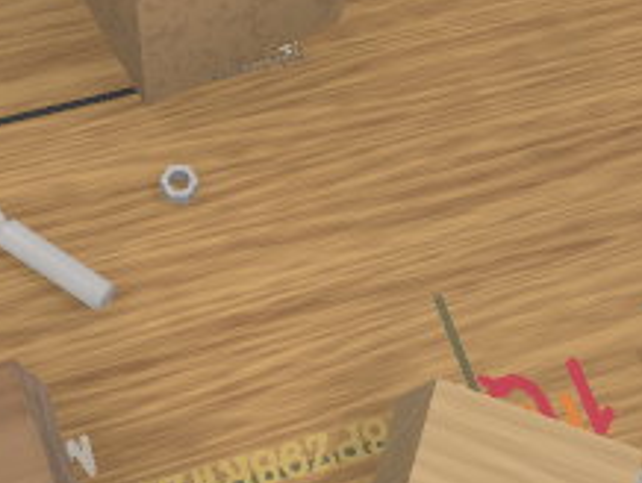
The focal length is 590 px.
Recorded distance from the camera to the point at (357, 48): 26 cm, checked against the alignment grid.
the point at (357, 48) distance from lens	26 cm
